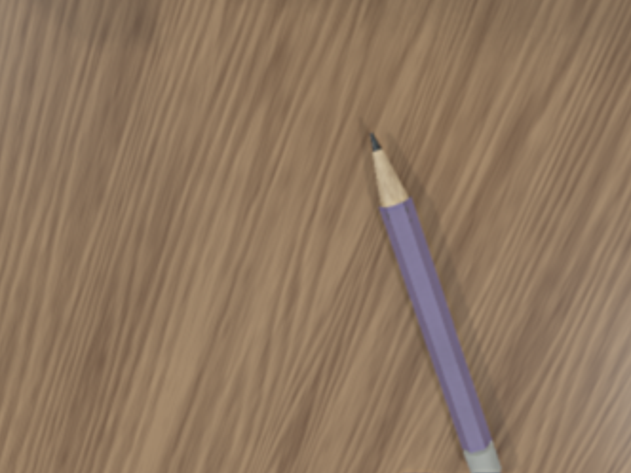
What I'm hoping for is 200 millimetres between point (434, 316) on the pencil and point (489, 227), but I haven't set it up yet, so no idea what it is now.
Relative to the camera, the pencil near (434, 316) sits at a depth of 214 millimetres.
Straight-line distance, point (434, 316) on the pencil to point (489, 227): 29 millimetres.
